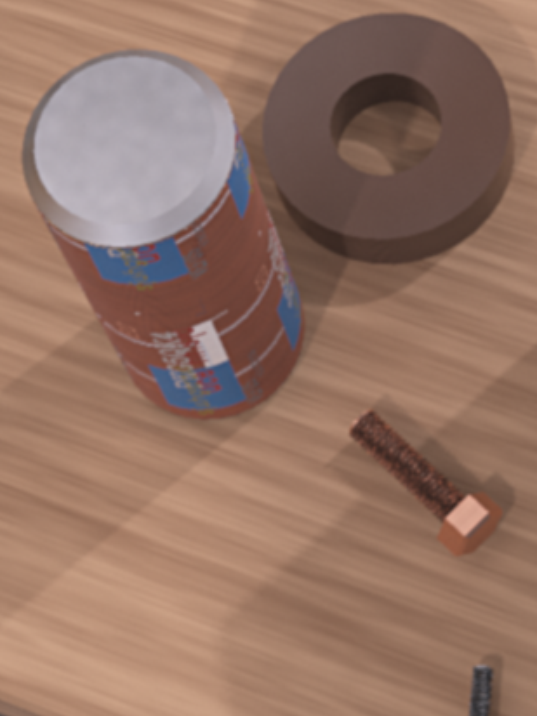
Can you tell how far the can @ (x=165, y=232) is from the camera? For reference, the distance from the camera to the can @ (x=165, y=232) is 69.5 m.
69.5 m can't be right. It looks like about 69.5 cm.

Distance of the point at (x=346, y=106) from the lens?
83.4 cm

